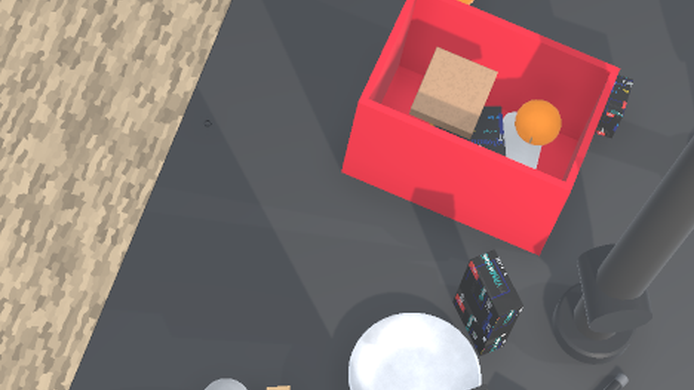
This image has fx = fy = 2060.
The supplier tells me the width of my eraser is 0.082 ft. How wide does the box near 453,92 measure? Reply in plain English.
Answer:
The box near 453,92: about 0.3 ft.
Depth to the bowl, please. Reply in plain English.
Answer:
About 9.1 ft from the camera.
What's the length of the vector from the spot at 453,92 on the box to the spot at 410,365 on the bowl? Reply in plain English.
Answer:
About 1.2 ft, straight-line.
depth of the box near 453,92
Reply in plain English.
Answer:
Depth: 9.1 ft.
